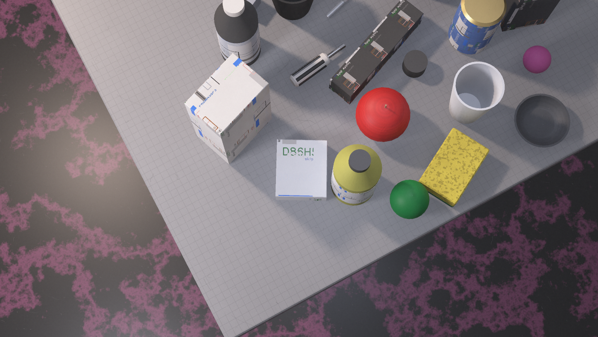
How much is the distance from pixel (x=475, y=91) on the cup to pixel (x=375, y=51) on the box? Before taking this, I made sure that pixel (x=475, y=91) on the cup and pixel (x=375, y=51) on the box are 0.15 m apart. 0.15 m
